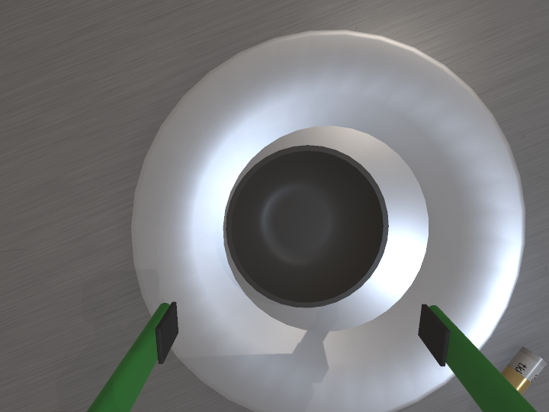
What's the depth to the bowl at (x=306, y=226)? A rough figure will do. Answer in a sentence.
The bowl at (x=306, y=226) sits about 19 centimeters away.
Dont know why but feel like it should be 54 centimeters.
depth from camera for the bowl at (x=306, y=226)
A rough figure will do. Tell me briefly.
Approximately 19 centimeters.
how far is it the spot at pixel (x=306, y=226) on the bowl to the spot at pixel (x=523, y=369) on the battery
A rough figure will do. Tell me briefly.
Approximately 17 centimeters.
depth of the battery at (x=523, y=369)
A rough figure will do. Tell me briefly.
Depth: 20 centimeters.
